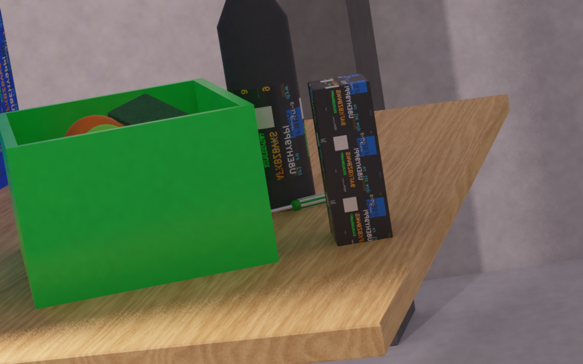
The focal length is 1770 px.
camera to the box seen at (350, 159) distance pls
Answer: Approximately 1.89 m
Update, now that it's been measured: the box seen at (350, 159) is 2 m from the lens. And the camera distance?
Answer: 2 m
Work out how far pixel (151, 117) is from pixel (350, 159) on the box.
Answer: Approximately 0.31 m
